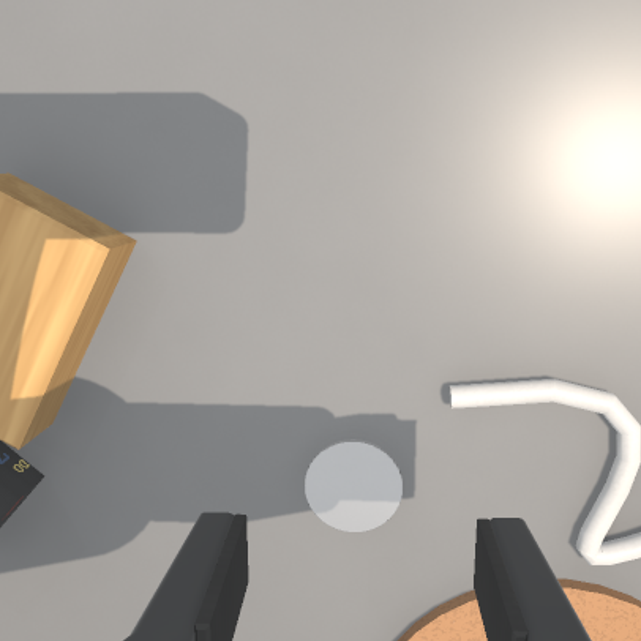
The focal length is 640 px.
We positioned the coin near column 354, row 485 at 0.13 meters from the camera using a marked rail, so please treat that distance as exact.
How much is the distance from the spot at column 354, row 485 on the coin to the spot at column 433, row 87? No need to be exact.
Approx. 0.08 meters.
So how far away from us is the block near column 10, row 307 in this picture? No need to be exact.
Approx. 0.11 meters.
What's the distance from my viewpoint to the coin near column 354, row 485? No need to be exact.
0.13 meters.
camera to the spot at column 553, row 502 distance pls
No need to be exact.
Approx. 0.13 meters.
